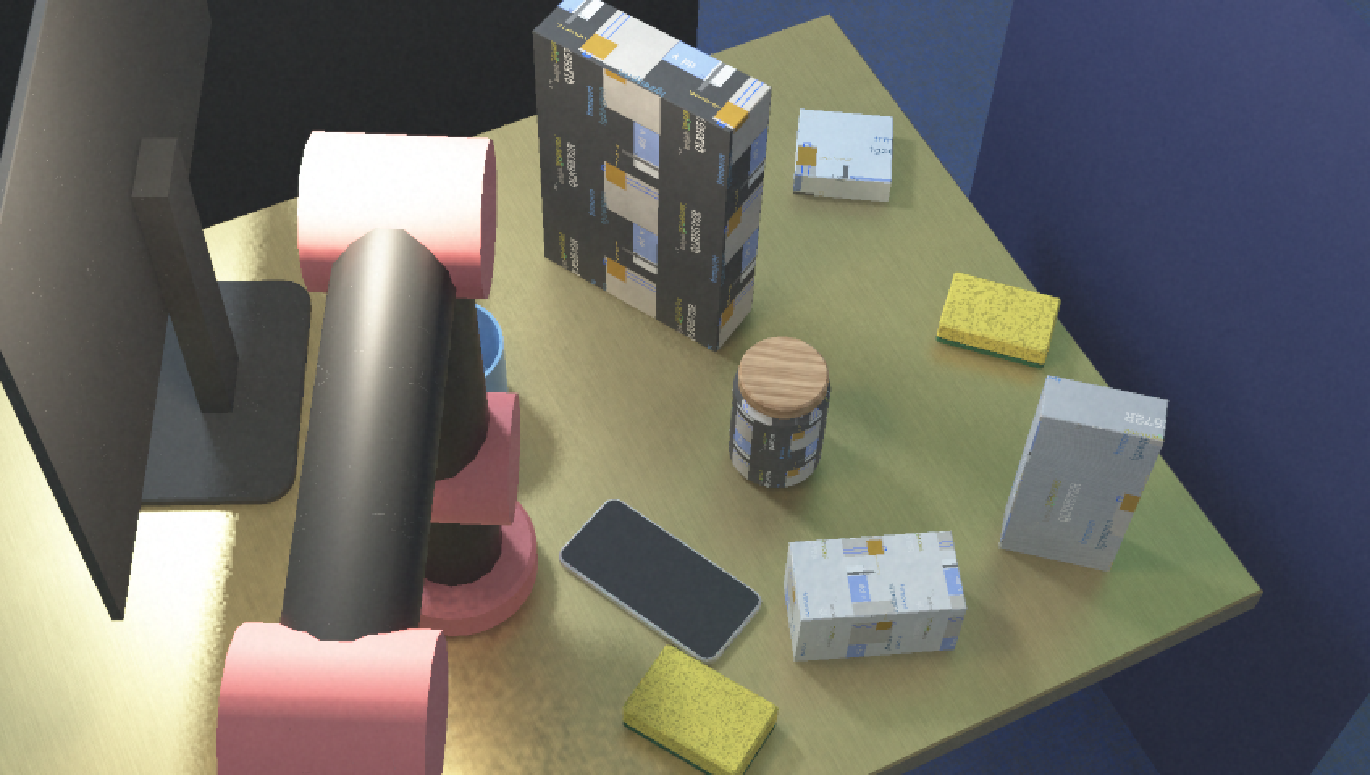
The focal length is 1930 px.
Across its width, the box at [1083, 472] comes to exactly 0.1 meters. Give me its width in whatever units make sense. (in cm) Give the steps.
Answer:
Actual size ≈ 10.0 cm (your figure)
Answer: 10.0 cm
